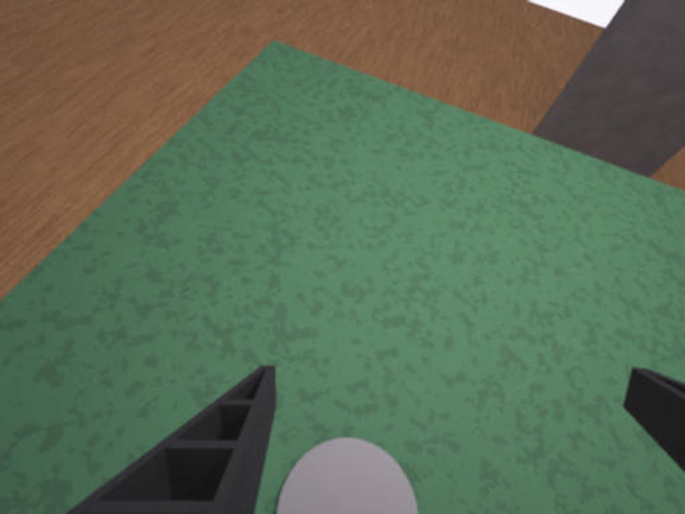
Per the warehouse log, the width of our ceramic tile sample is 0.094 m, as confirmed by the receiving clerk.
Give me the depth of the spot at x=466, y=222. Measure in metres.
0.437
